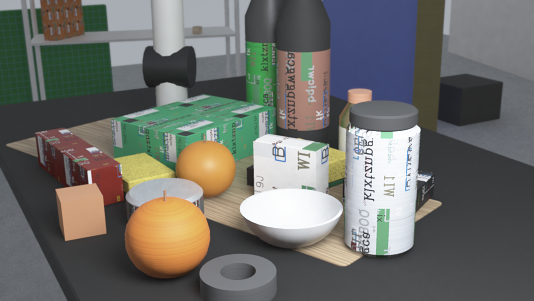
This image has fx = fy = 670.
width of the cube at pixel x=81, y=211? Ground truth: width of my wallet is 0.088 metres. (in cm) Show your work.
Distance ≈ 70.5 cm
Endpoints: (59, 215), (103, 208)
Size in the image = √((103 − 59)² + (215 − 208)²) = 45 px
Real size = distance × size in the image ÷ focal length = 70.5 × 45 ÷ 670 = 4.7 cm
